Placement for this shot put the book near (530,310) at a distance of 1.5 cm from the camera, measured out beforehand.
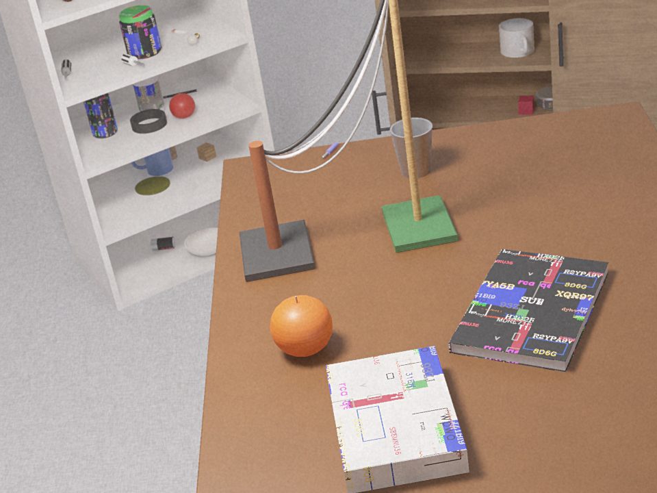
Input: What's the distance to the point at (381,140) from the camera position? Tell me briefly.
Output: Somewhere near 2 m.
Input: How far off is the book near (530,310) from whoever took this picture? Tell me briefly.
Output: Roughly 1.5 m. The 1.5 cm figure must have the wrong number or unit.
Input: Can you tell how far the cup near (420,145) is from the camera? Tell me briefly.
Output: It's 1.9 m away.
